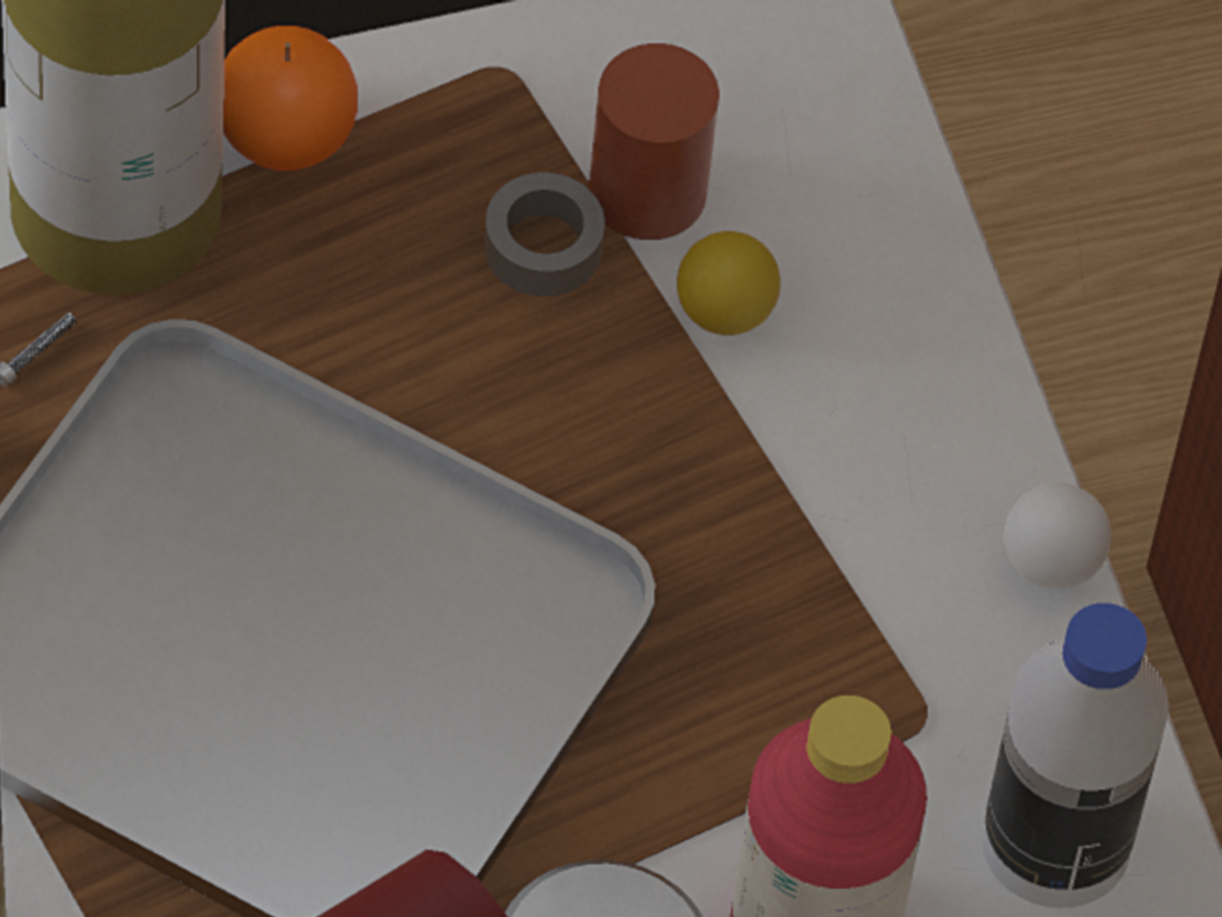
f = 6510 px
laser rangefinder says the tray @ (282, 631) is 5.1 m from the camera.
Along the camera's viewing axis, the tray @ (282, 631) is 5.1 m out.
